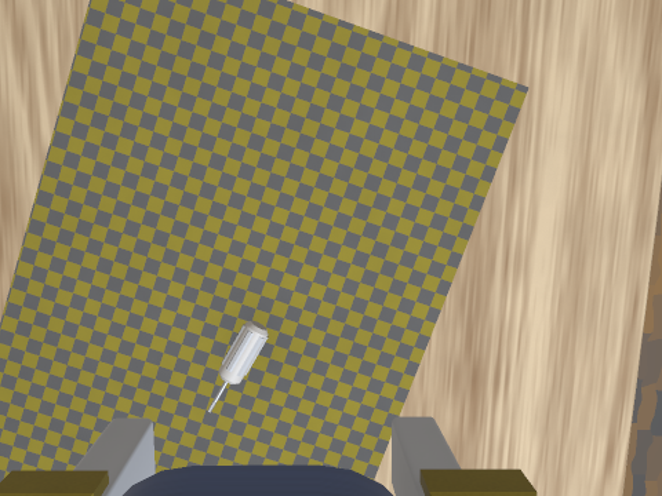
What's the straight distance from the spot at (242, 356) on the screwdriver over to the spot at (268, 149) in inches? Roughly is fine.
Approximately 6 inches.
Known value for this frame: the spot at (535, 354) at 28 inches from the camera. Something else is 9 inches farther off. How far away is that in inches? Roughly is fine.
37 inches.
